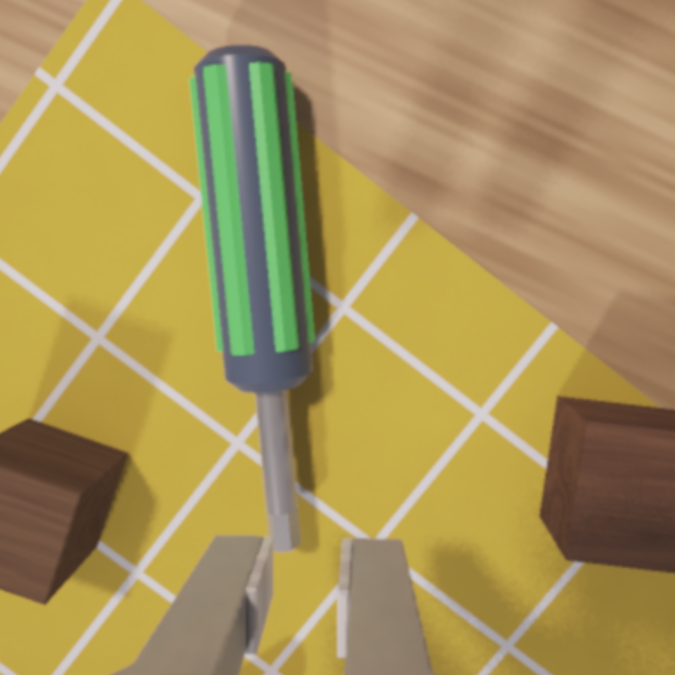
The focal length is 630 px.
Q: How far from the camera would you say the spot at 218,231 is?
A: 143 mm
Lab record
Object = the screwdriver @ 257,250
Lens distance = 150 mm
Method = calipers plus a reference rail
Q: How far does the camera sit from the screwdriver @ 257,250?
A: 150 mm
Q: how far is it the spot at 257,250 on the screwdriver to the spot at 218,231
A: 11 mm
